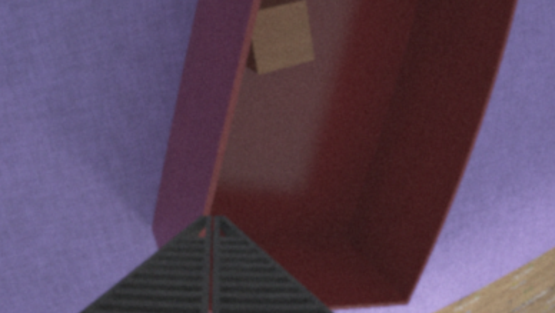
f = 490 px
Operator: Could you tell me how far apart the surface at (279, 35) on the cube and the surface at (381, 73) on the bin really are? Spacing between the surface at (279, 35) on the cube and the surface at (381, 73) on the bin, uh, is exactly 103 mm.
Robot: 103 mm.
